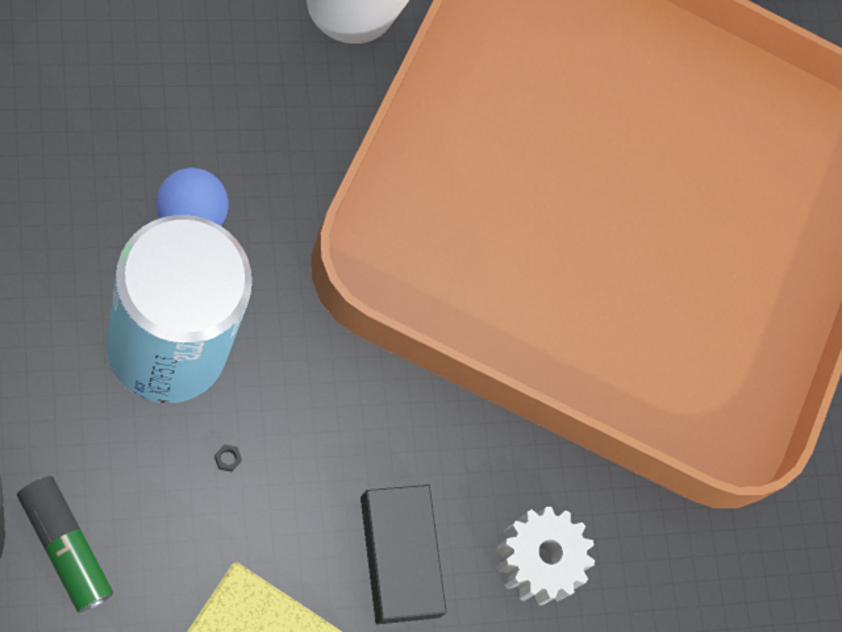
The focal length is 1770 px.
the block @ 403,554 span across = 3.8 cm
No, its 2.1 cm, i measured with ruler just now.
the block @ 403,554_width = 2.1 cm
